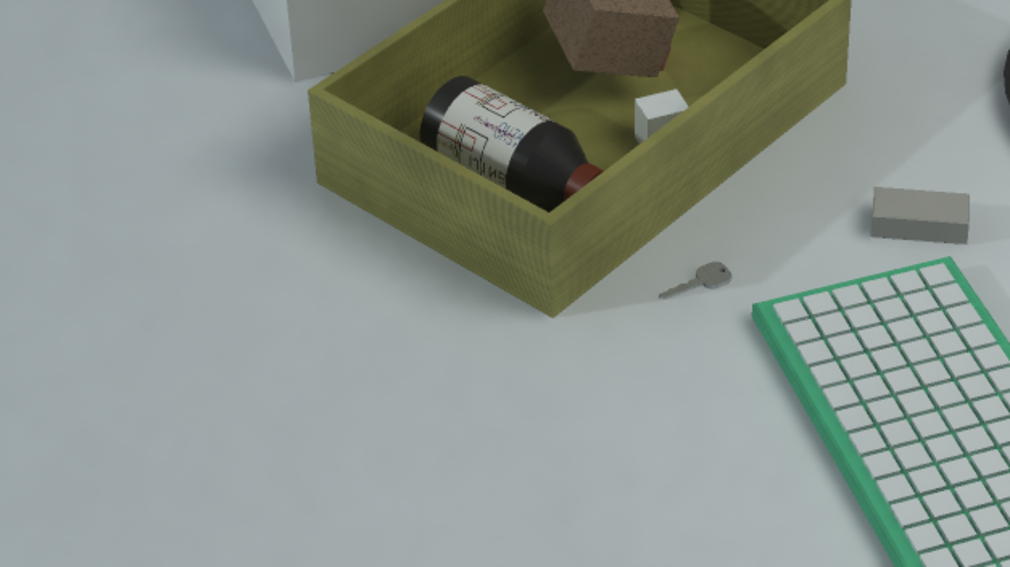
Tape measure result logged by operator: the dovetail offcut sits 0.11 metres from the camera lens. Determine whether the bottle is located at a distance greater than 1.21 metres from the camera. yes
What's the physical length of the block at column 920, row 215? 0.06 metres
